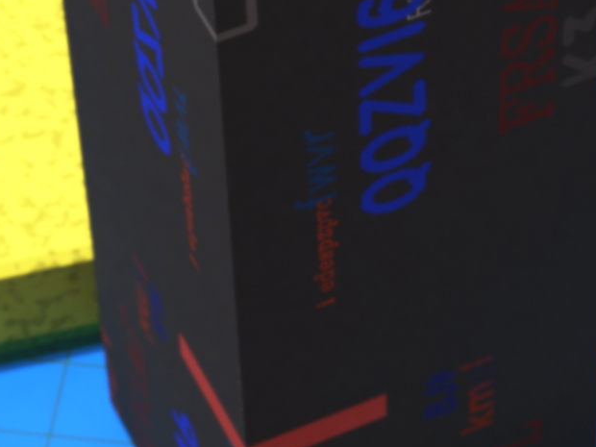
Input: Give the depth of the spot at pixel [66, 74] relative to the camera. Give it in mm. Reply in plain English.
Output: 682 millimeters from the camera.
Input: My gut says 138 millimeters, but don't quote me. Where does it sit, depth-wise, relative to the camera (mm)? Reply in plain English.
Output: About 682 millimeters.
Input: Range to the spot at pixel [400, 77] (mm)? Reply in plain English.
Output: Close to 518 millimeters.
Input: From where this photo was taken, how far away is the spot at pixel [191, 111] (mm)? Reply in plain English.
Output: The depth is 522 millimeters.
